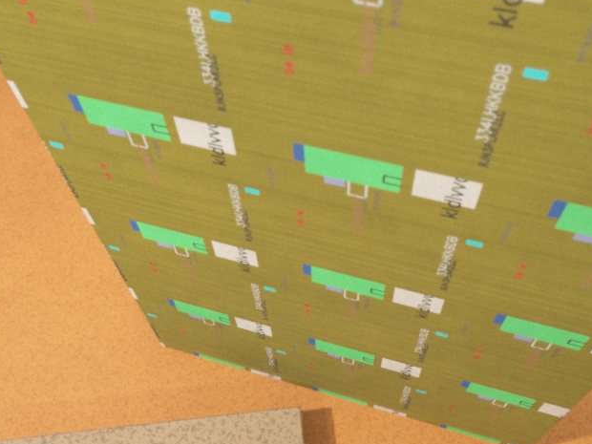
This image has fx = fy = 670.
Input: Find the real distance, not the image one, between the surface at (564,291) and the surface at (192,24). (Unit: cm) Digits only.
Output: 13.2
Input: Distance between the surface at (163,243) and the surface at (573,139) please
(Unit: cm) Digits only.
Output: 16
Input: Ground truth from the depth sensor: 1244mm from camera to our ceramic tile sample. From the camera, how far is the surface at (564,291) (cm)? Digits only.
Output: 19.9
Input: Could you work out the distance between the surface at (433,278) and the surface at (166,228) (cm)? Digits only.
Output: 9.9
